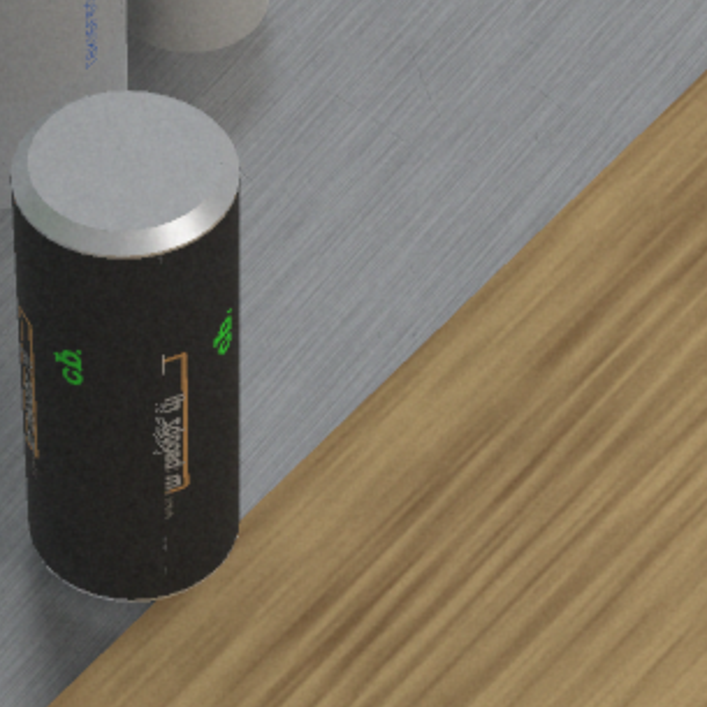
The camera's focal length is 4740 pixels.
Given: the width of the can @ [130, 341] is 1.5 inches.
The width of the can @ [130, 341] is 1.5 inches.
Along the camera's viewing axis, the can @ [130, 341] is 31.6 inches out.
